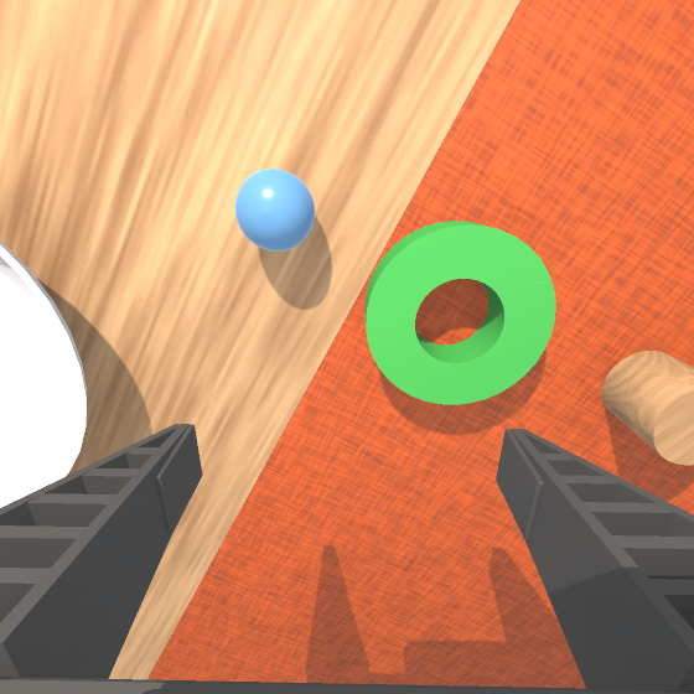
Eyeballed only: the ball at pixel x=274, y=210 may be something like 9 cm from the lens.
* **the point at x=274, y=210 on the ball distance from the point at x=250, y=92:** 5 cm
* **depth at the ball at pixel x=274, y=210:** 12 cm
